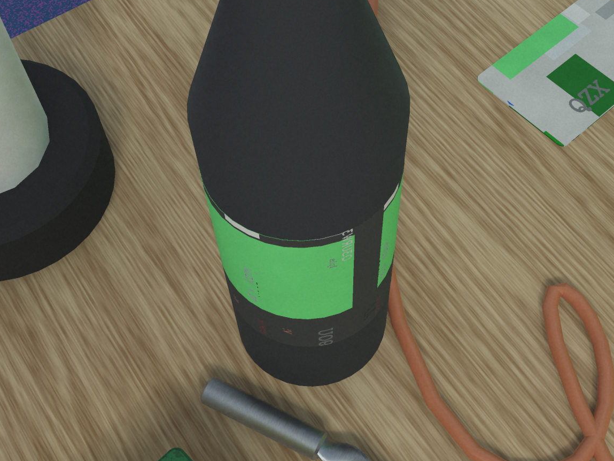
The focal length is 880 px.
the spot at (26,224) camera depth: 13.5 inches.
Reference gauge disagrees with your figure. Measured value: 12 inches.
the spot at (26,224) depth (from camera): 12 inches.
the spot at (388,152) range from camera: 7.9 inches.
